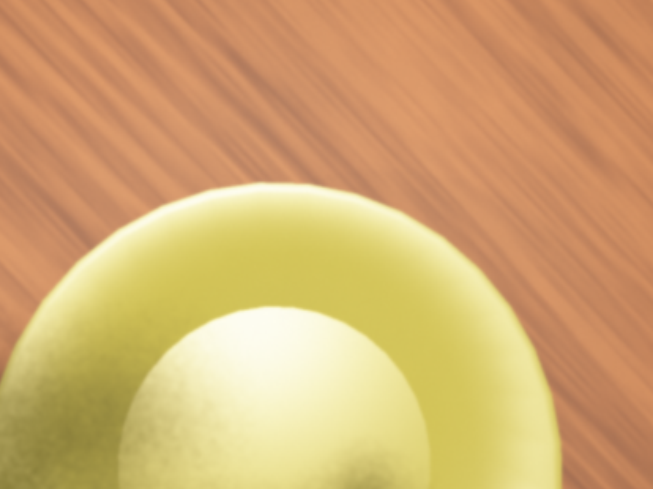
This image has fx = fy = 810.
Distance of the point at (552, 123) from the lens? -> 30.9 centimetres, roughly.
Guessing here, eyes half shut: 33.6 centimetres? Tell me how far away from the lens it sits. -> Its depth is about 30.9 centimetres.
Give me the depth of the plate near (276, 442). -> 27.3 centimetres.
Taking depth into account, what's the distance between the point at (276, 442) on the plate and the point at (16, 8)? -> 17.6 centimetres or so.
